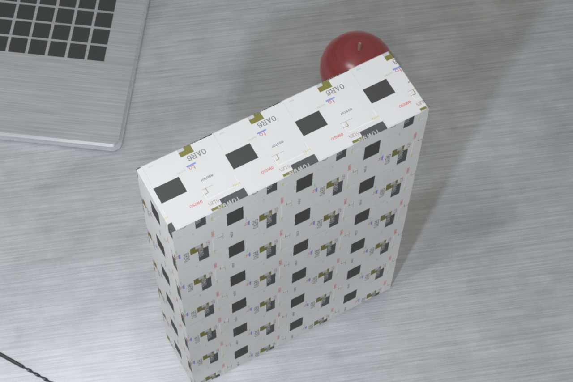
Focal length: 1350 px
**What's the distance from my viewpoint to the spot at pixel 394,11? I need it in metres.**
1.322

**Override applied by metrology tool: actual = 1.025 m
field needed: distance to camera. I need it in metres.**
1.025

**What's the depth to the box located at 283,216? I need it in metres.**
0.724

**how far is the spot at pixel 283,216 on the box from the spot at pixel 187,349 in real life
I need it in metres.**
0.146

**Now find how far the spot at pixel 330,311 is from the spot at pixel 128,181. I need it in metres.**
0.176

